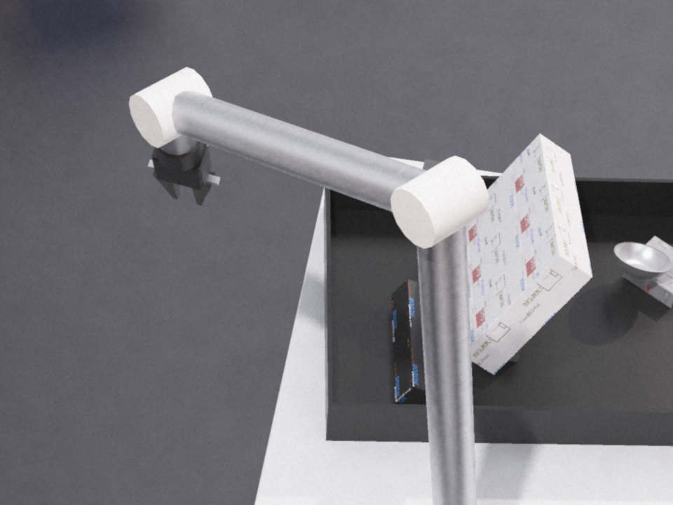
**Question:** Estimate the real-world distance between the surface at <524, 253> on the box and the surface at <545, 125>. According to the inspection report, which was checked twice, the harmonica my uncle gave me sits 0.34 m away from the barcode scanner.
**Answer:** About 1.55 m

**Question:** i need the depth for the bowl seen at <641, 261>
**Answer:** About 2.53 m

